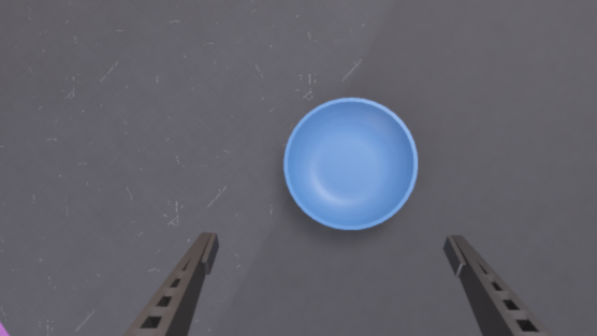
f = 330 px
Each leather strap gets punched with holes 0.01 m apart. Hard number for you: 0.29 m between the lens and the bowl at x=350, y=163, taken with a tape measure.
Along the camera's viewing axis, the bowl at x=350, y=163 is 0.29 m out.
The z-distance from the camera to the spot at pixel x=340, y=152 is 0.29 m.
